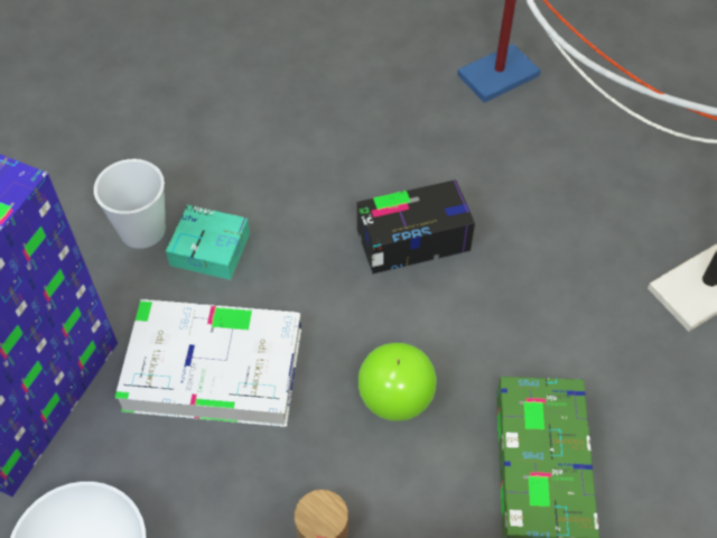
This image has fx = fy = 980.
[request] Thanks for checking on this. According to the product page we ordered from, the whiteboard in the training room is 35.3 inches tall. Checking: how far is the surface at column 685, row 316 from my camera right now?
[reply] I'd estimate 43.1 inches.
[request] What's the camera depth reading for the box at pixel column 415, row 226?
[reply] 43.8 inches or so.
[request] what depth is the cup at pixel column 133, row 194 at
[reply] Maybe 46.1 inches.
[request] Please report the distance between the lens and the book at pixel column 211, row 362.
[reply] I'd estimate 41 inches.
